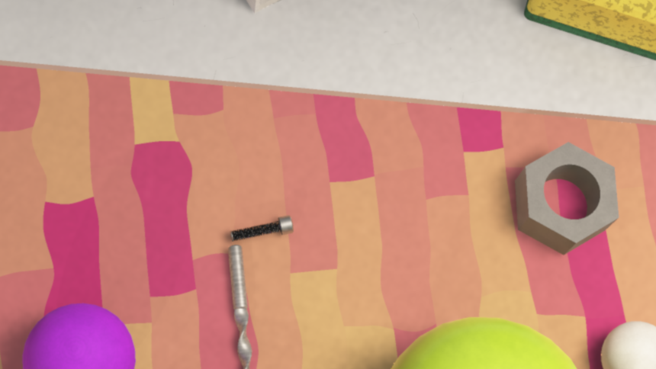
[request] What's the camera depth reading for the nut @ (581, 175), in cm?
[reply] 57.6 centimetres.
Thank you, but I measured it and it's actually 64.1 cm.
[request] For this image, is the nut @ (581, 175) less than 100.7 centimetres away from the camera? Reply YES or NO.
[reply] YES.
